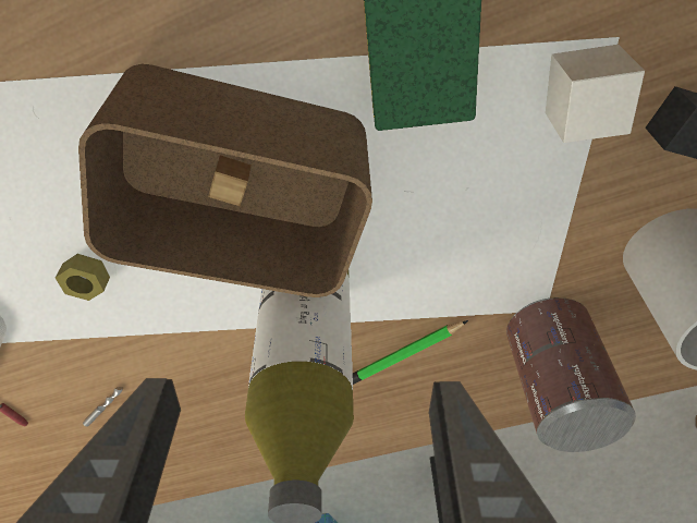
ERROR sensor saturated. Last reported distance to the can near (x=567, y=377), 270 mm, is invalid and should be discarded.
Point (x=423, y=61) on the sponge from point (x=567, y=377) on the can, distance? 260 mm.
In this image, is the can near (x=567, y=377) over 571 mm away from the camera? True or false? False.
